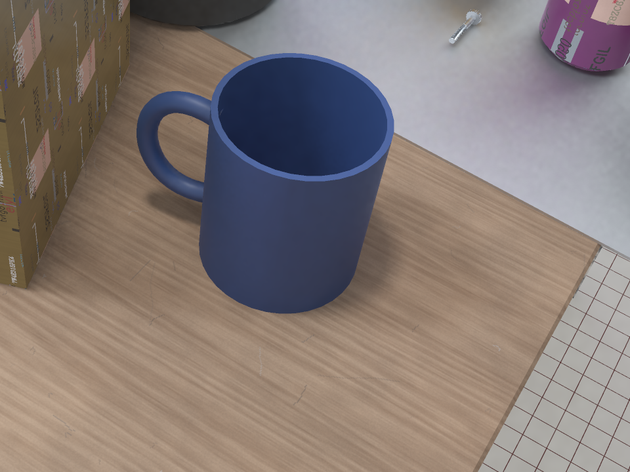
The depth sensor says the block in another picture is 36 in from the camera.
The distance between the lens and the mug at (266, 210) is 17 in.
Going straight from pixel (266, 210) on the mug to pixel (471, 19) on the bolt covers 11 in.
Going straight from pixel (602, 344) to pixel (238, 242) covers 49 in.
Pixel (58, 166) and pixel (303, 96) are 5 in apart.
